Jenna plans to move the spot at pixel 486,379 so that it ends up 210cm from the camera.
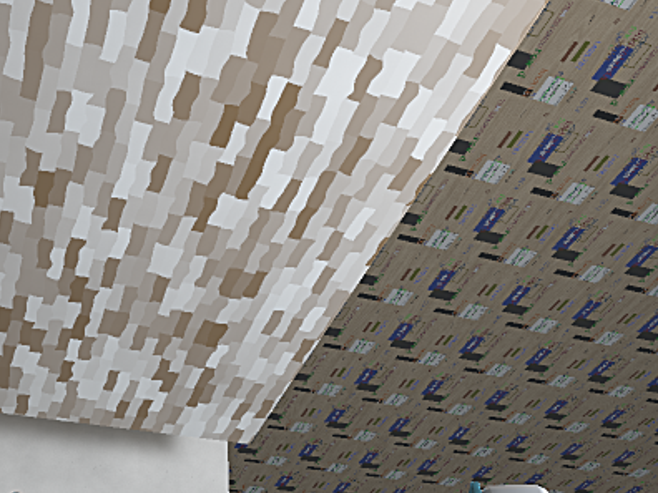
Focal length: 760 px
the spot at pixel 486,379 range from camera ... 212.1cm
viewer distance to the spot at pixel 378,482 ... 251.2cm
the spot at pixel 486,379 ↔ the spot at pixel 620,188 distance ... 70.9cm
